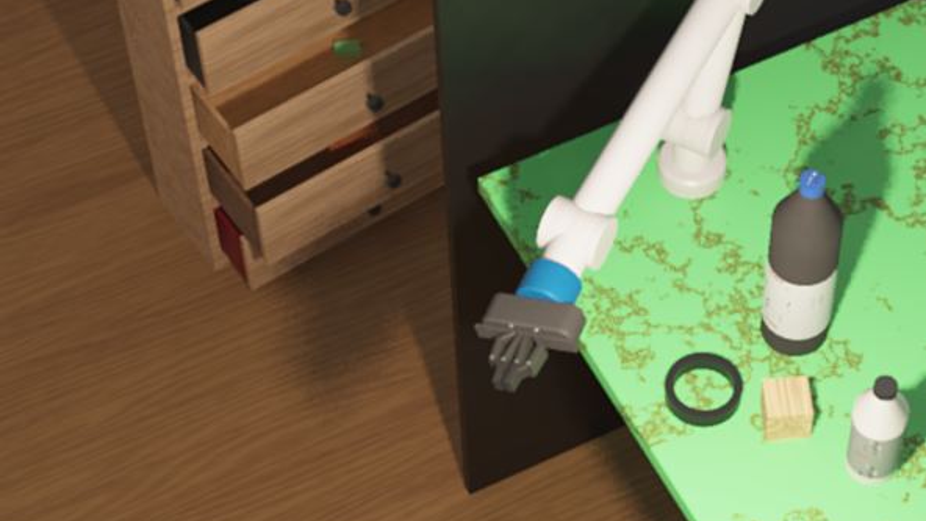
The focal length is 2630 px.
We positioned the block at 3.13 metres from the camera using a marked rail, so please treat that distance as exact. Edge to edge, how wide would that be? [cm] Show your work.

Depth ~ 313.0 cm (given)
Endpoints: (760, 410), (810, 406)
Size in the image = sqrt((810 - 760)**2 + (410 - 406)**2) = 50 px
Real size = depth * size in the image / focal length = 313.0 * 50 / 2630 = 6.0 cm
